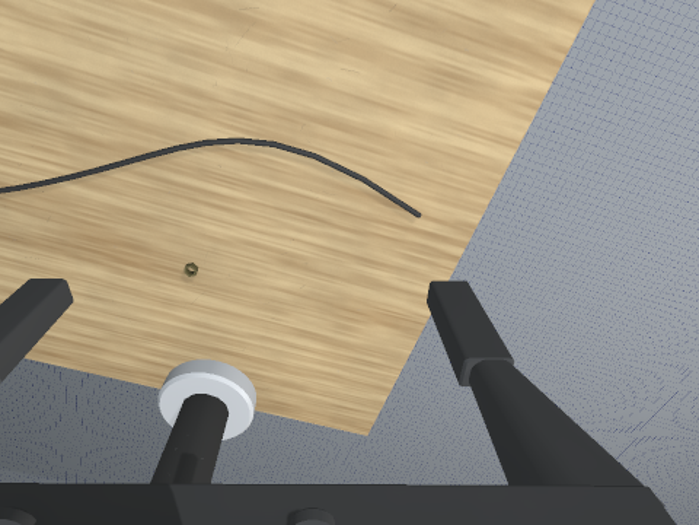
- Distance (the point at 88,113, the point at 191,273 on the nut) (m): 0.13
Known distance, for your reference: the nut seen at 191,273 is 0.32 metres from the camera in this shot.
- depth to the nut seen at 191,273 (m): 0.32
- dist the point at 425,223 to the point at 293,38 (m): 0.15
